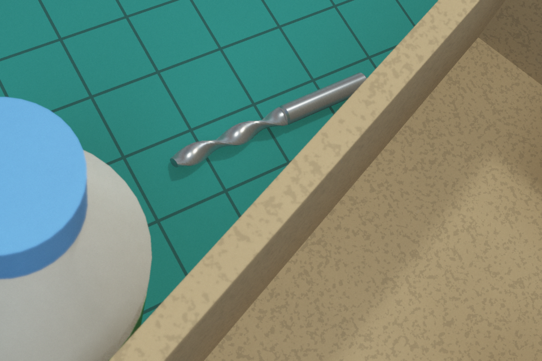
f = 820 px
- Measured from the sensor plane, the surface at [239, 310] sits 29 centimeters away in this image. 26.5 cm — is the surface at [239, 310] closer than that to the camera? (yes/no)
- no
